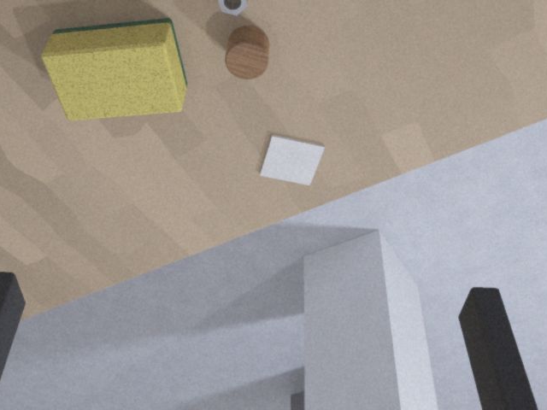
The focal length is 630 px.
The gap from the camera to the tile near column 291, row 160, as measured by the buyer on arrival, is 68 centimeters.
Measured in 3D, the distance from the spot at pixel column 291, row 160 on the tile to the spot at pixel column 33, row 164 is 29 centimeters.
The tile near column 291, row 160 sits 68 centimeters from the camera.
